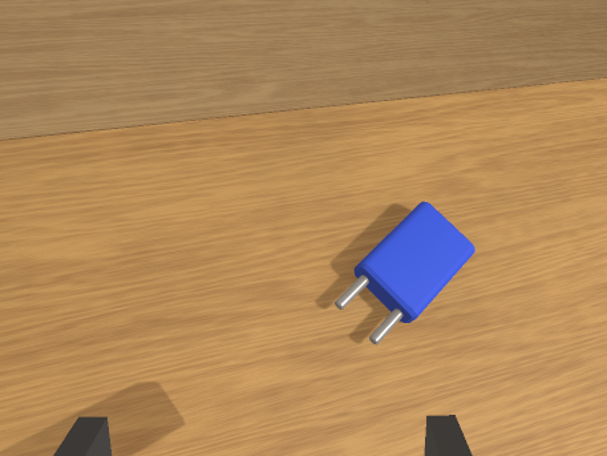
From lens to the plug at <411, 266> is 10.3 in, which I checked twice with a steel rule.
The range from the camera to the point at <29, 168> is 10.1 in.
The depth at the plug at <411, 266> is 10.3 in.
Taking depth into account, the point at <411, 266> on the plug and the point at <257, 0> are 63 in apart.
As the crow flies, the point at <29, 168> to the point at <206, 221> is 3.3 in.
